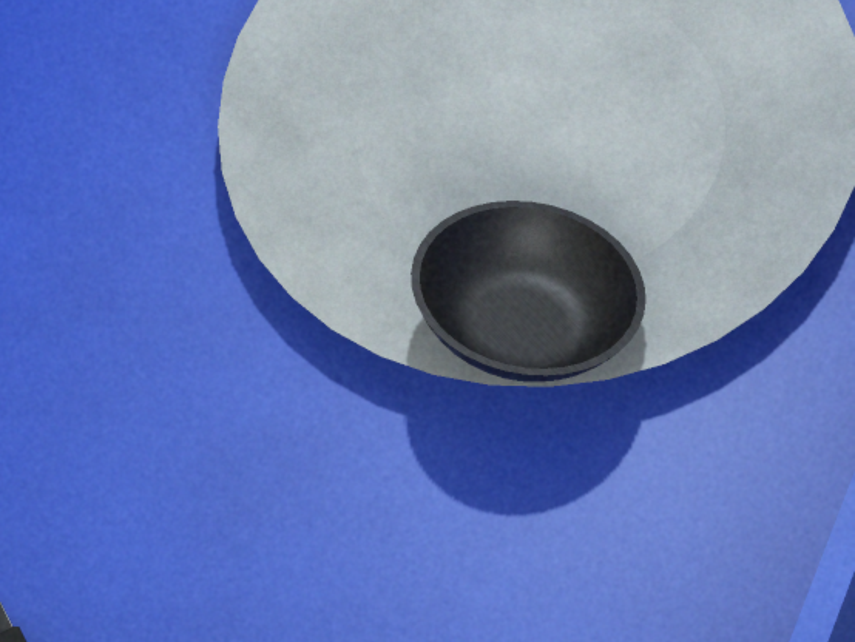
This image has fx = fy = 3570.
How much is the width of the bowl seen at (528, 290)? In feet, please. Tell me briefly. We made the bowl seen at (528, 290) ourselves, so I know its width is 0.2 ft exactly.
Based on your figure, 0.2 ft.
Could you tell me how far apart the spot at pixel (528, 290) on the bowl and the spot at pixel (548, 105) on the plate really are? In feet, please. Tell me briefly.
Straight line: 0.2 ft.
